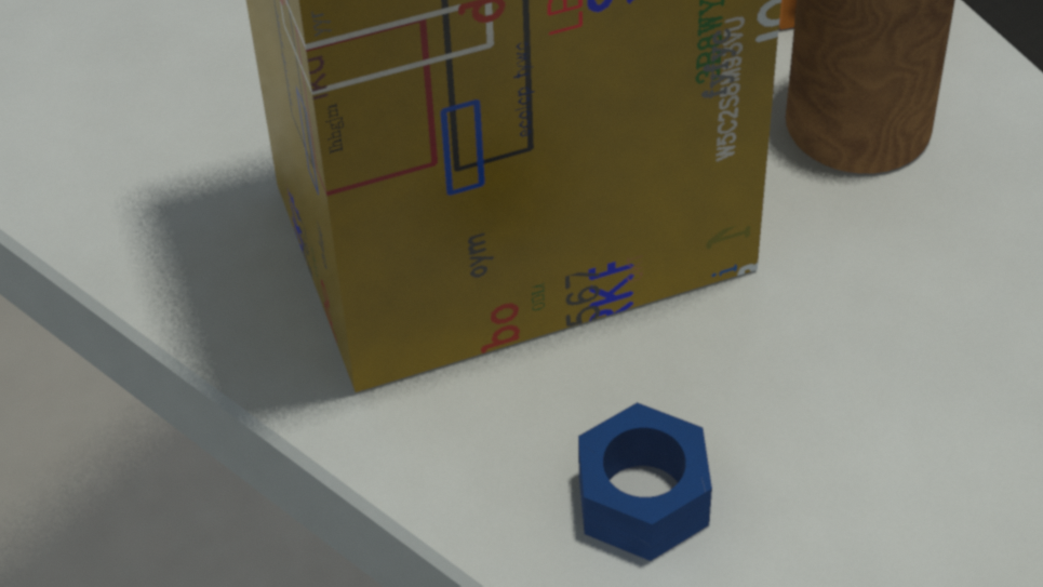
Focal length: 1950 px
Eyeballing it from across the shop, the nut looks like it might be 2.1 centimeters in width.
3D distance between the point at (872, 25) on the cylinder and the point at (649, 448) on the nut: 10.6 centimeters
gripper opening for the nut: 2.6 centimeters
